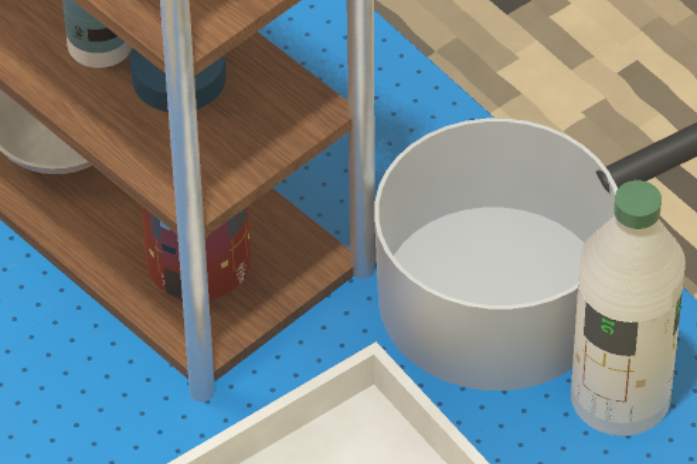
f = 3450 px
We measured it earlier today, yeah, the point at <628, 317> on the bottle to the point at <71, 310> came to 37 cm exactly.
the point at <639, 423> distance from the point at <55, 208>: 40 cm.
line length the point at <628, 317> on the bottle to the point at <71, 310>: 37 cm.
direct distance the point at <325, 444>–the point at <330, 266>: 13 cm.
